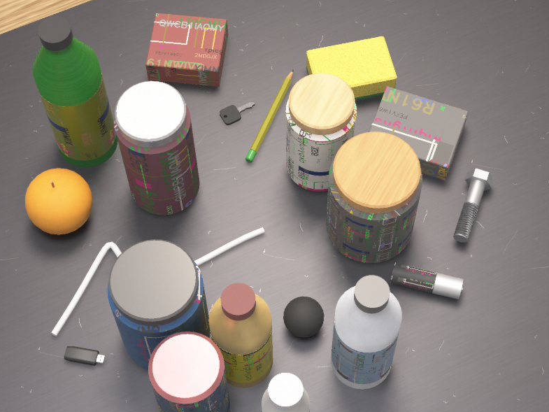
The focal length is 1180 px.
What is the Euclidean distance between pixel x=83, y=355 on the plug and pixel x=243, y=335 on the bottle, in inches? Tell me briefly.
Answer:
My estimate is 7.7 in.
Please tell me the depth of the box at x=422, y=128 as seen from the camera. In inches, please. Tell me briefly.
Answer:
Around 48.5 in.
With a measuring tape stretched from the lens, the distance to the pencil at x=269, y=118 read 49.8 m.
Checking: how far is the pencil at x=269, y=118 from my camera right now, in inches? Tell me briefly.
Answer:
It looks closer to 49.8 in, so I'd double-check that 49.8 m.
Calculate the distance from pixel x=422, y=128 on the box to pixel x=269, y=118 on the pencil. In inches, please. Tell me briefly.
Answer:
Just about 6.4 in.
